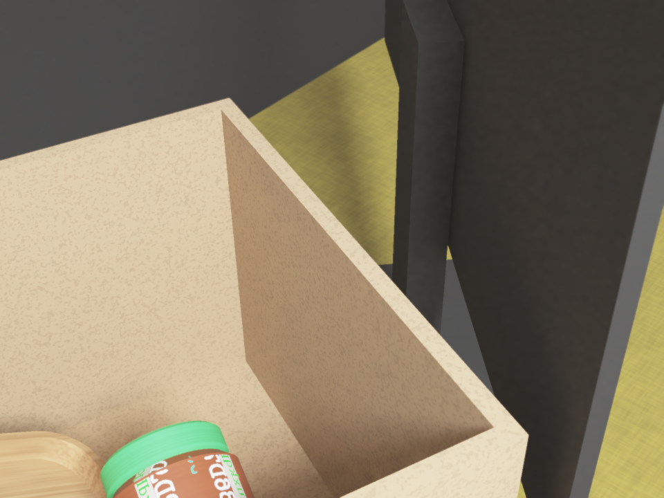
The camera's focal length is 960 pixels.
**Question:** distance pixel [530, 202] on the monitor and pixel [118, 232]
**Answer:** Approximately 281 mm.

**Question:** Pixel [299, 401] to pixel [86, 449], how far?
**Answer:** Approximately 141 mm.

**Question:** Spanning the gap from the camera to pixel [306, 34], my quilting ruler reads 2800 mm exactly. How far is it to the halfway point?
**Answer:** 1400 mm.

